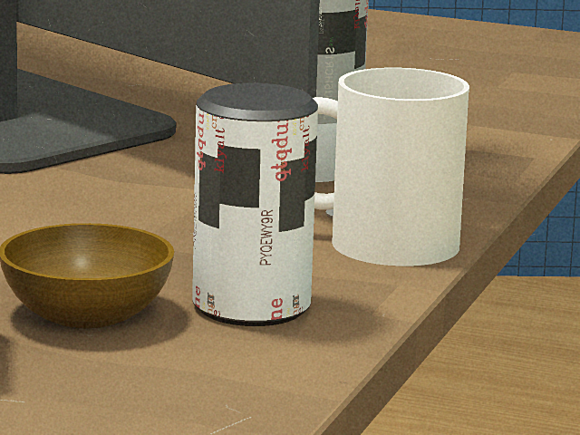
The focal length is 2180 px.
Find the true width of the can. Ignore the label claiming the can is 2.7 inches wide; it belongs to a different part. 2.6 inches
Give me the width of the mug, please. 3 inches
